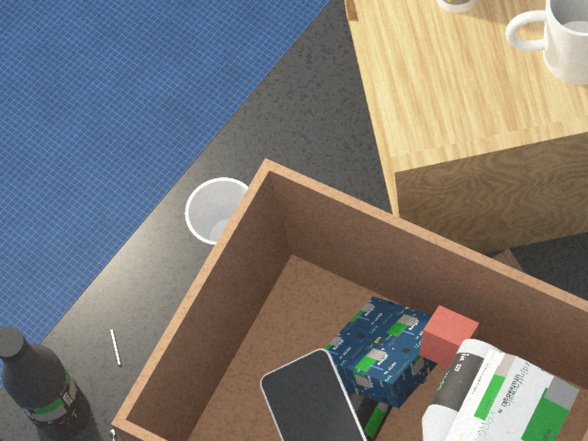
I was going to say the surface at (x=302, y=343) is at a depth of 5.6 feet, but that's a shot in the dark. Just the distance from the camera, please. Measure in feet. approx. 6 feet
